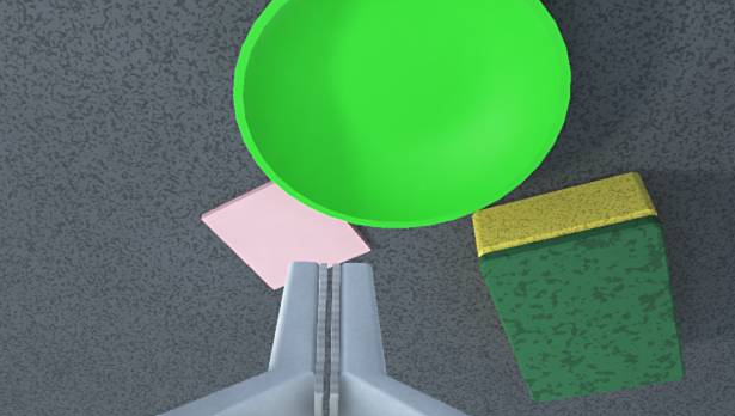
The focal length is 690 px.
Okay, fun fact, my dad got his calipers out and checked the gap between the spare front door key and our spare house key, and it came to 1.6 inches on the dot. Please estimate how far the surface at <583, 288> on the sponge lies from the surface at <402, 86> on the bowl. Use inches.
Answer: A straight line from the surface at <583, 288> on the sponge to the surface at <402, 86> on the bowl would be 4.2 inches long.
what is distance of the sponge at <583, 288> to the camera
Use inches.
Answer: The sponge at <583, 288> has a depth from the camera of 10.7 inches.
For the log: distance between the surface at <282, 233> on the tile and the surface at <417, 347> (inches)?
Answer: Measured point to point, the surface at <282, 233> on the tile and the surface at <417, 347> are 4 inches apart.
